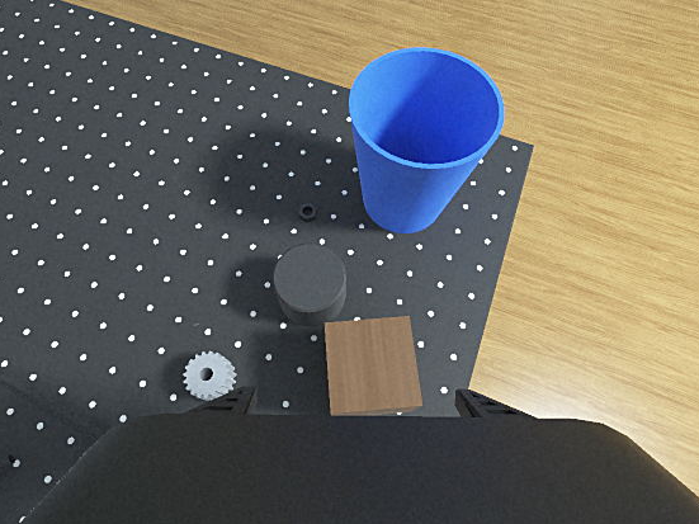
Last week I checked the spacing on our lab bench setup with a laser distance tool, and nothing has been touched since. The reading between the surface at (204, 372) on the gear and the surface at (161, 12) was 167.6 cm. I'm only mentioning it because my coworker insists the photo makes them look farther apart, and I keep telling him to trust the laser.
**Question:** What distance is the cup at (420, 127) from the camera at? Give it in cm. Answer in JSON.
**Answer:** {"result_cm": 32.3}

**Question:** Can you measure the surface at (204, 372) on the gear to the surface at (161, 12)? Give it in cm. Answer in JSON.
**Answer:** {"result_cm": 167.6}

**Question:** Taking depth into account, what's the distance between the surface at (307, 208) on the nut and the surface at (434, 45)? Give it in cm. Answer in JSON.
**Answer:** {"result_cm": 138.3}

